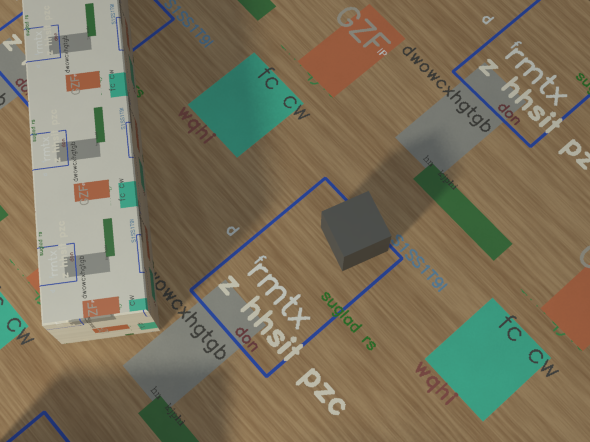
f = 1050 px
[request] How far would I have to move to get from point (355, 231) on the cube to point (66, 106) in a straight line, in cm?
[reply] ~15.1cm
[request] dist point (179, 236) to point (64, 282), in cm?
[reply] ~7.1cm
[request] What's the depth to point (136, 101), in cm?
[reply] ~54.7cm
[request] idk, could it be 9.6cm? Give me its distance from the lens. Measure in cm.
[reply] ~54.7cm
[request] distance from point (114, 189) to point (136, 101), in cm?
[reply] ~7.3cm
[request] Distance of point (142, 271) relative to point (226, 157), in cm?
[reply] ~9cm
